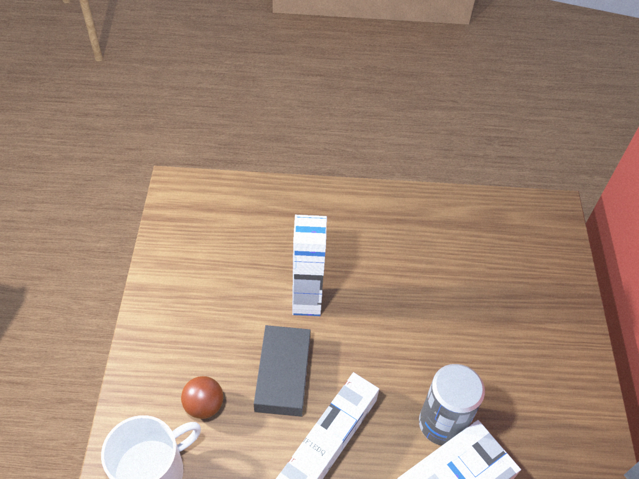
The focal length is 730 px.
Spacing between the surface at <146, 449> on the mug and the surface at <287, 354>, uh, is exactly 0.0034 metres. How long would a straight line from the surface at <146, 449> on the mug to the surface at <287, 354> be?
That 0.0034 metres doesn't fit this picture. I'd estimate 0.228 metres.
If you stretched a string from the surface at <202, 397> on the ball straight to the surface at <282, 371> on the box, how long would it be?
~0.119 metres.
